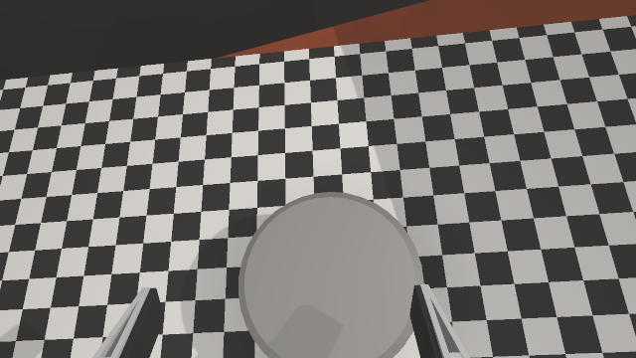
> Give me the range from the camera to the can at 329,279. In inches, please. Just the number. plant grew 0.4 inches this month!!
7.4
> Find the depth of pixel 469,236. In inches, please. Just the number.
8.8
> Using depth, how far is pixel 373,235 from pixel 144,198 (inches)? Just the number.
5.6
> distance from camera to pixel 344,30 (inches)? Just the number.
11.1
